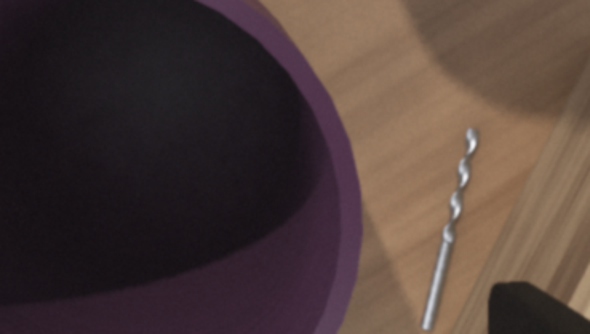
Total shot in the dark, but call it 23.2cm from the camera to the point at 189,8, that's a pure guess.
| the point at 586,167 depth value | 21.6cm |
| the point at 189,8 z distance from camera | 23cm |
